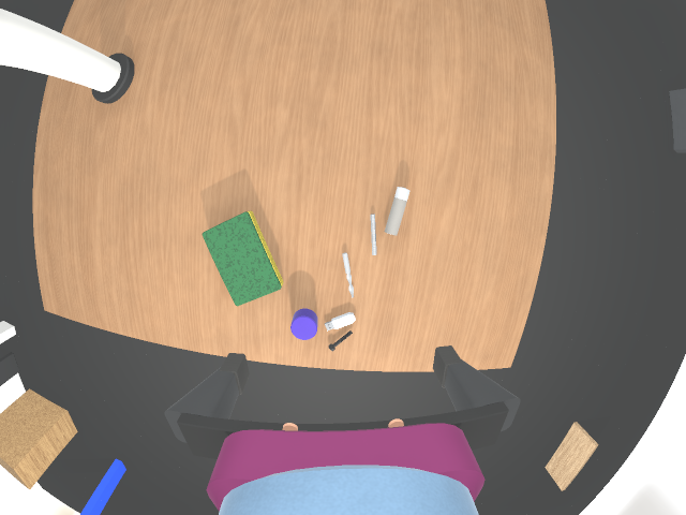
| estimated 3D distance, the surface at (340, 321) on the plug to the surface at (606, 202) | 1.75 meters |
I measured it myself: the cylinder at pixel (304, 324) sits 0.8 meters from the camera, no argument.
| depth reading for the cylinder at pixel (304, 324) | 0.8 meters |
